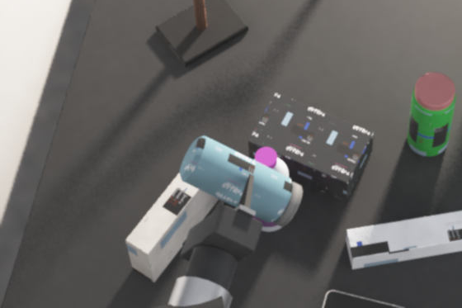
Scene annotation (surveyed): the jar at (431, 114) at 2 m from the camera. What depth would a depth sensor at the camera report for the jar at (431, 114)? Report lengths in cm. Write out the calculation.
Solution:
Depth ≈ 200.0 cm (from the question)
There's nothing to calculate: the depth is 200.0 cm.
